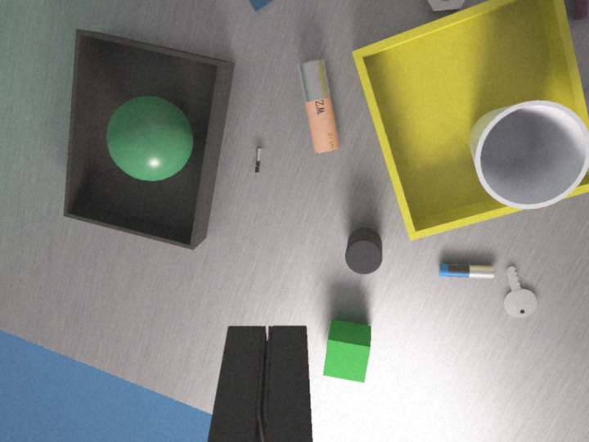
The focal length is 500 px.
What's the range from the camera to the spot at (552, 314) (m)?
It's about 0.431 meters away.
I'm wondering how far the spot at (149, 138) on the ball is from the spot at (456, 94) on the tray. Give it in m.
Roughly 0.236 meters.
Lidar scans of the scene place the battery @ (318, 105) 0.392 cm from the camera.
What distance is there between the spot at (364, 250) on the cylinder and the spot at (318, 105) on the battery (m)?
About 0.12 meters apart.
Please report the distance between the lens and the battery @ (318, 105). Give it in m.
That 0.392 cm doesn't fit this picture. I'd estimate 0.392 meters.
